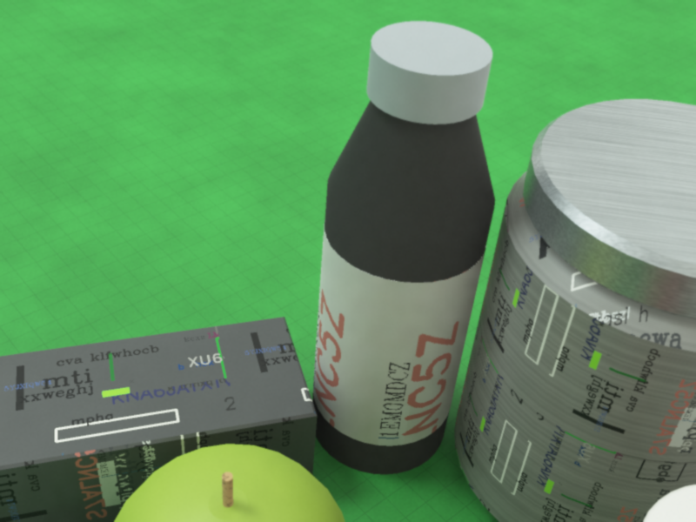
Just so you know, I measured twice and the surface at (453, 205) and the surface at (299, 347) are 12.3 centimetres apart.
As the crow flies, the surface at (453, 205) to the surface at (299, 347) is 12.3 centimetres.
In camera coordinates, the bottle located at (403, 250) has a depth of 22 centimetres.
